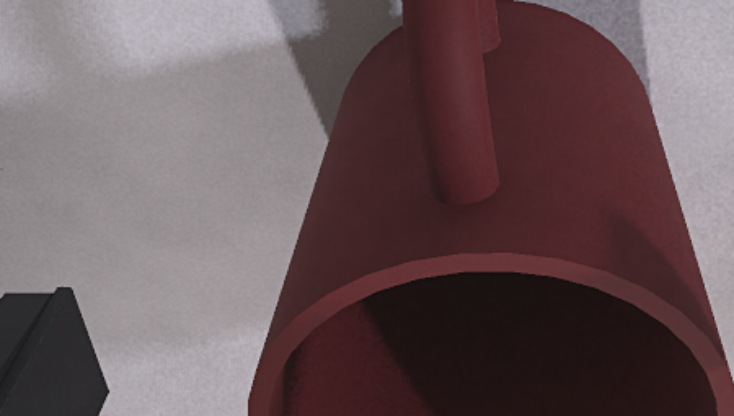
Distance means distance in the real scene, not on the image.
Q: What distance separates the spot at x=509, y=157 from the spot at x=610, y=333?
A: It comes to 67 millimetres.
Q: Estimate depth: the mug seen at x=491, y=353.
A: 187 millimetres from the camera.
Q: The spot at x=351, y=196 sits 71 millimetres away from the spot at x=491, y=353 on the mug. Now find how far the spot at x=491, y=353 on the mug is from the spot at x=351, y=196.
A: 71 millimetres
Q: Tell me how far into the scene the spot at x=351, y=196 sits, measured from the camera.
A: 132 millimetres.
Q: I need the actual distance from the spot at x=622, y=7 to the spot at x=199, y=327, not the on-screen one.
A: 138 millimetres
